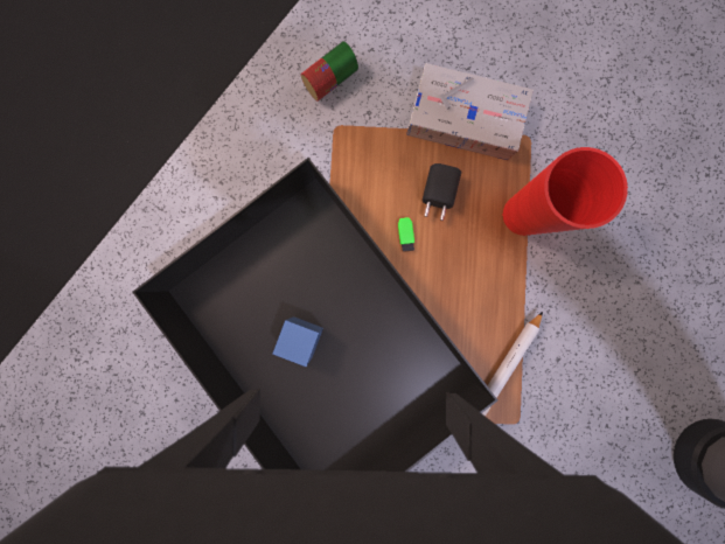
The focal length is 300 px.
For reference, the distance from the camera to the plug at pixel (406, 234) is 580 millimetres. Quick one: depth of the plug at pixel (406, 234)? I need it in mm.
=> 580 millimetres
